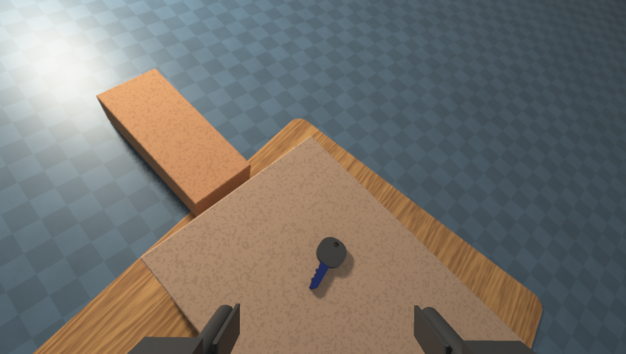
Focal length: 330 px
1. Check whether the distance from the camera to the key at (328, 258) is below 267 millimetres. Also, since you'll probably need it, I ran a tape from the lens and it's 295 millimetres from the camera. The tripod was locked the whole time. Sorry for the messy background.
No.
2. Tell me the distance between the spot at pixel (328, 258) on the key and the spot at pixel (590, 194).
540 millimetres.
